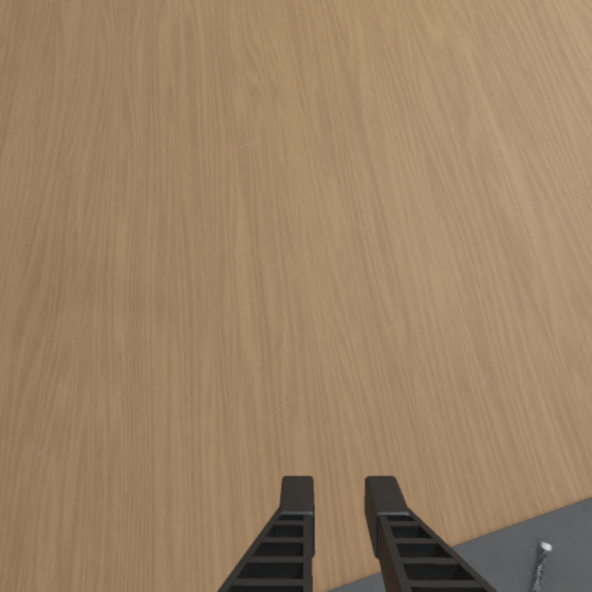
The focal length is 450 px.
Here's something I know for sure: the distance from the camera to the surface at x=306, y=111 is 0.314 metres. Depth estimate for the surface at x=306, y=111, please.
0.314 metres
